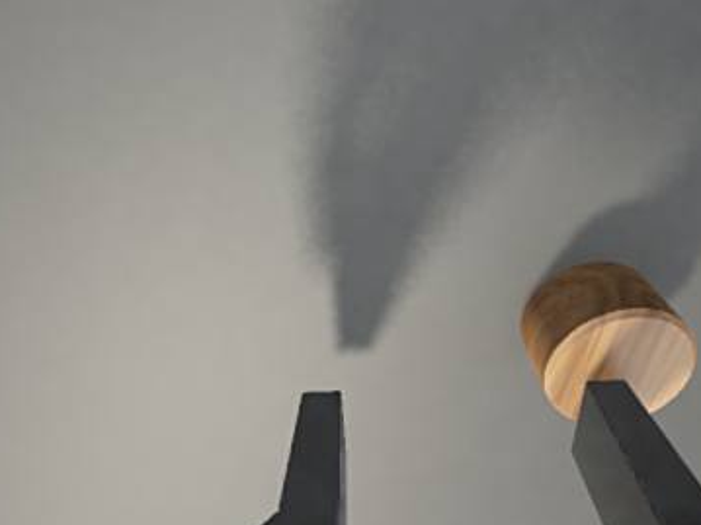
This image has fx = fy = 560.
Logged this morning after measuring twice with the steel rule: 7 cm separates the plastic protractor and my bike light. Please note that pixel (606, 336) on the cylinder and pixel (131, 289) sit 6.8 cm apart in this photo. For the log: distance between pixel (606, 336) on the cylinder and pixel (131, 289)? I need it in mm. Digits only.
68
